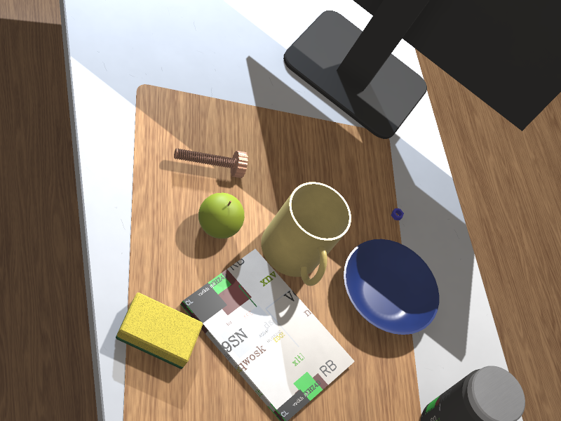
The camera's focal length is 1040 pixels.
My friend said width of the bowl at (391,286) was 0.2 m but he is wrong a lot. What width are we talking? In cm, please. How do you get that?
Depth ≈ 148.2 cm
Edges: (353, 249), (428, 324)
Size in pixels = sqrt((428 - 353)^2 + (324 - 249)^2) = 106 px
Real size = depth * size in pixels / focal length = 148.2 * 106 / 1040 = 15.1 cm
